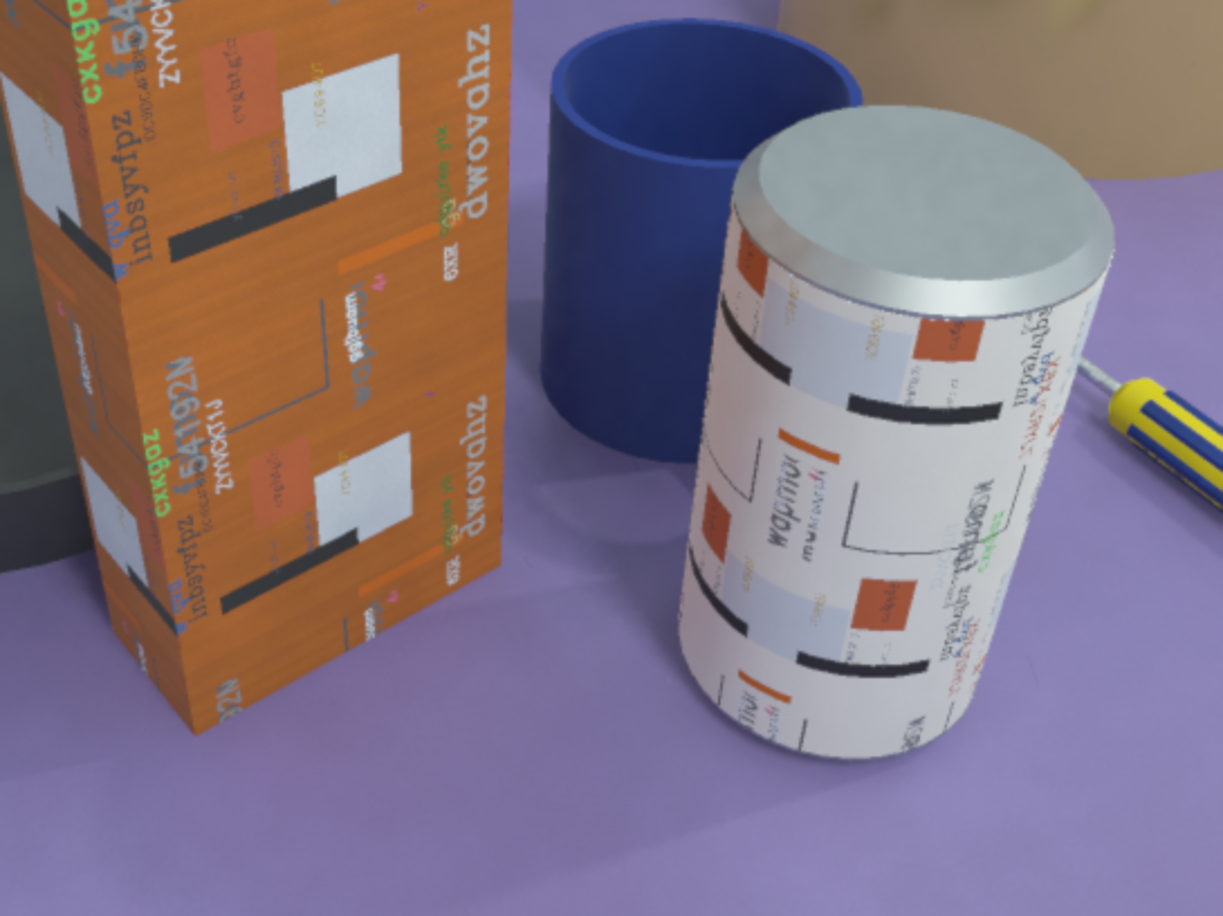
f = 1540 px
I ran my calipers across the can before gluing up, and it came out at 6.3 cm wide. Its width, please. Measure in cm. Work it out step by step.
Real size ≈ 6.3 cm (from the question)
No estimate is needed, so the answer is 6.3 cm.
